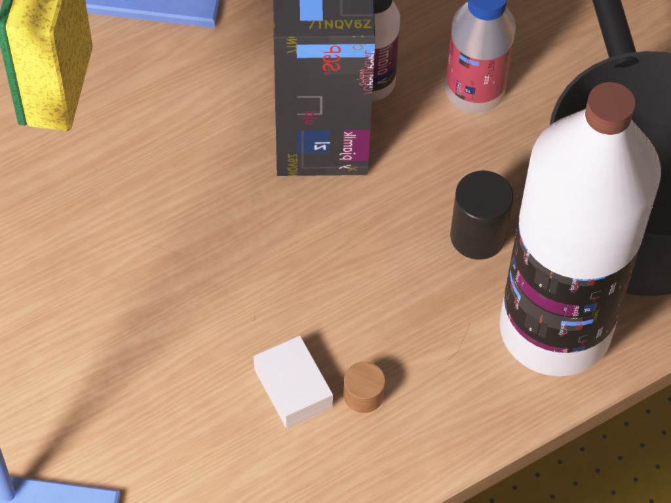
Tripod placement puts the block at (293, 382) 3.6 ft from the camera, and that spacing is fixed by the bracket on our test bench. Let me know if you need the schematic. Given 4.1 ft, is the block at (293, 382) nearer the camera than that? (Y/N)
Y
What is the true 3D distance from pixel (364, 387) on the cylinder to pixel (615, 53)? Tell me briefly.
0.8 ft
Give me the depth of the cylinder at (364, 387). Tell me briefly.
The depth is 3.6 ft.
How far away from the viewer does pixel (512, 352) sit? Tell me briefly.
That's 3.7 ft.
